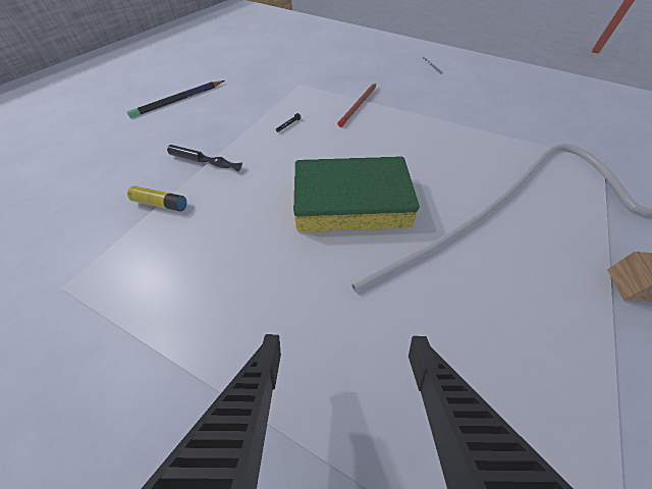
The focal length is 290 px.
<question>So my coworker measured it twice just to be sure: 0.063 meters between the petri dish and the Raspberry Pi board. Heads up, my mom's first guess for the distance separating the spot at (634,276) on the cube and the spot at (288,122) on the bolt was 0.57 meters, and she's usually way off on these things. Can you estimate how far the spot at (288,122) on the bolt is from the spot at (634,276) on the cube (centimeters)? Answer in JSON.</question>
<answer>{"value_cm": 33.2}</answer>
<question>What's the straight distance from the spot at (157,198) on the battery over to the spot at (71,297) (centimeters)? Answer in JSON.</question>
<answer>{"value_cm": 9.8}</answer>
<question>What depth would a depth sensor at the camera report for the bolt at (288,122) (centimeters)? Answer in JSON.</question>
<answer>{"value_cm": 33.3}</answer>
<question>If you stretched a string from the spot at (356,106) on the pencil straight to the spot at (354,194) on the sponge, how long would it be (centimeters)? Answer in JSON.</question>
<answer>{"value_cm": 17.2}</answer>
